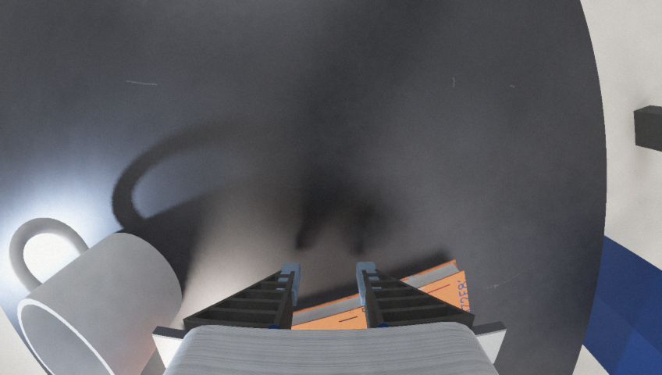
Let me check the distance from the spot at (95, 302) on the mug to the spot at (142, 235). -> 6.4 cm.
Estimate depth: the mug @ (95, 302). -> 10.6 cm.
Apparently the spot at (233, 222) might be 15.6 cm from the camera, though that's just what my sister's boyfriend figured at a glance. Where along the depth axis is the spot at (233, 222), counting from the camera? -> 16.3 cm.
